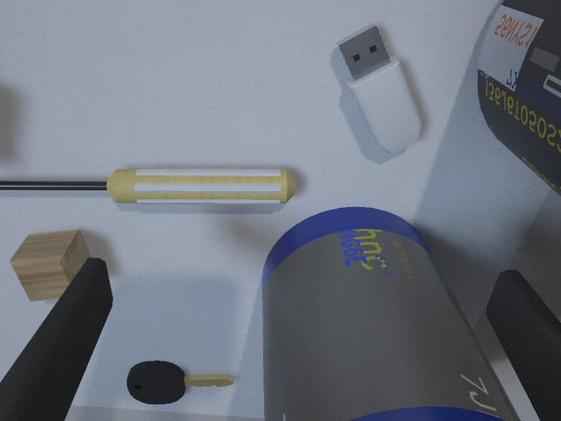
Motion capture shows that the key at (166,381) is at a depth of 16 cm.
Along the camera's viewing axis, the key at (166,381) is 16 cm out.
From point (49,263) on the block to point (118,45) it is 5.7 cm.
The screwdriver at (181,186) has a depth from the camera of 11.3 cm.
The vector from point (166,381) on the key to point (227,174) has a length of 8.6 cm.
